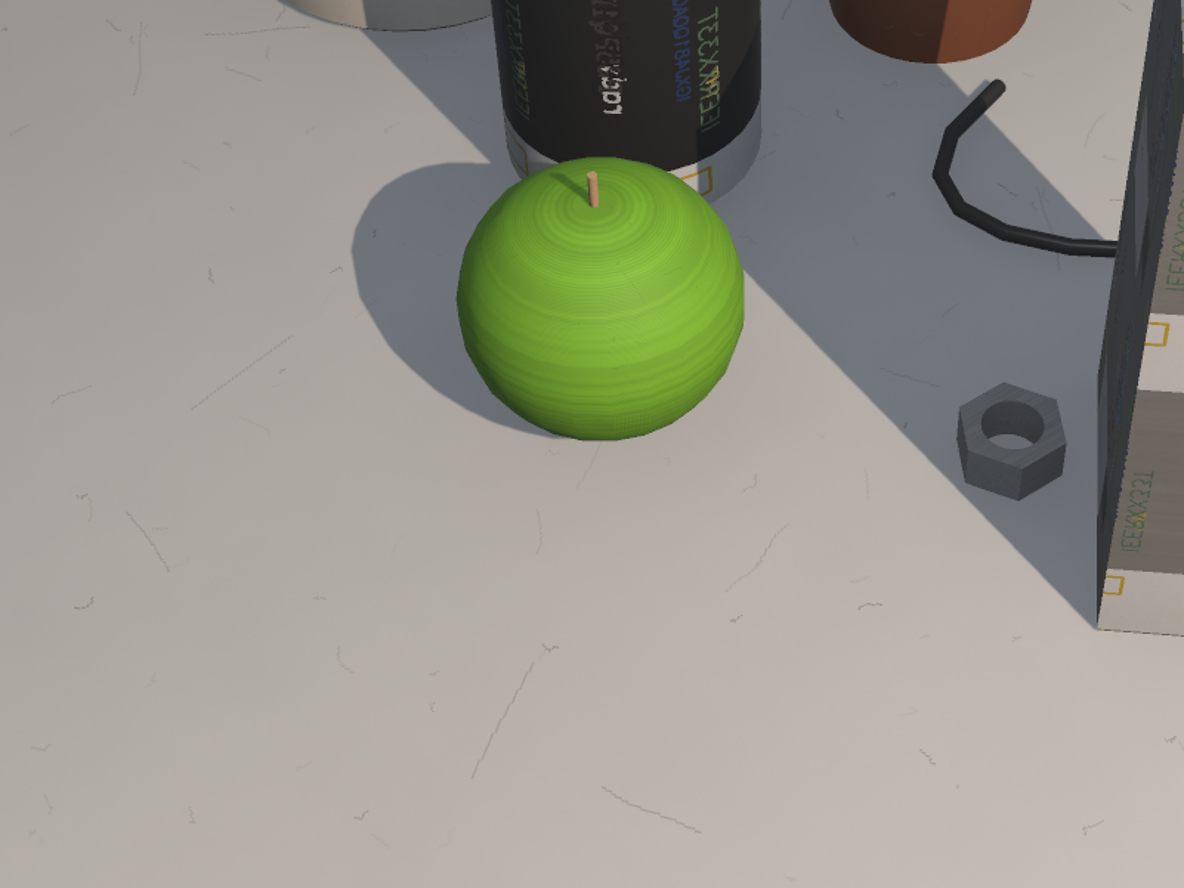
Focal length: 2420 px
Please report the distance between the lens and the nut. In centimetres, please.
63.7
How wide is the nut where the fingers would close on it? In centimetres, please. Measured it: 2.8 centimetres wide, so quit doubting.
2.8
